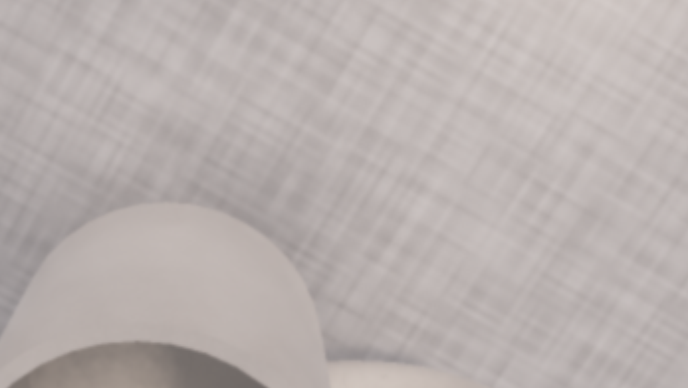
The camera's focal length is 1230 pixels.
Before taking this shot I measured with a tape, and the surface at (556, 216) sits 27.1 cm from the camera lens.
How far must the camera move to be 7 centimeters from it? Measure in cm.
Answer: 20.1 centimeters
